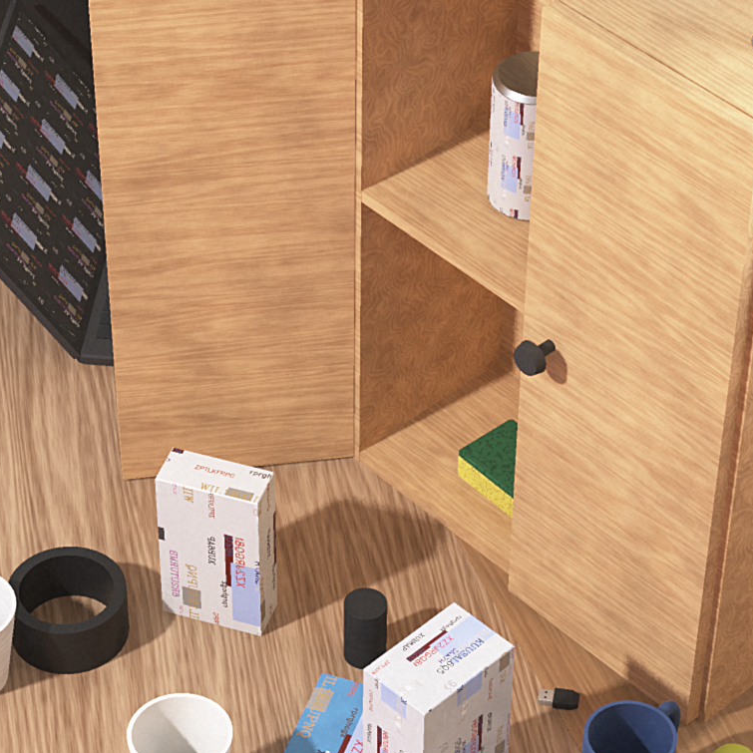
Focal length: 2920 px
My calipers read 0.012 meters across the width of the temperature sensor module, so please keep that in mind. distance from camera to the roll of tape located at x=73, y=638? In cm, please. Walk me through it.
Actual size ≈ 8.8 cm
Edge pixels: (15, 613), (126, 606)
Apparent size = √((126 - 15)² + (613 - 606)²) = 111 px
Distance = focal length × actual size / apparent size = 2920 × 8.8 / 111 = 231.5 cm
